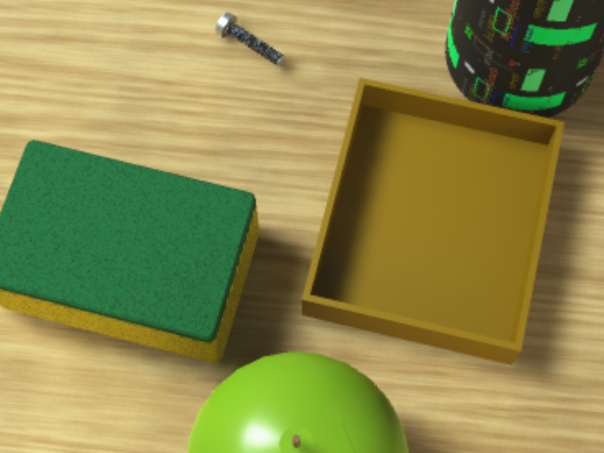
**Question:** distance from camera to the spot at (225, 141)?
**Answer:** Approx. 49.6 centimeters

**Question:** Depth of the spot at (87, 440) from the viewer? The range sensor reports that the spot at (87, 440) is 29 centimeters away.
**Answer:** 29 centimeters

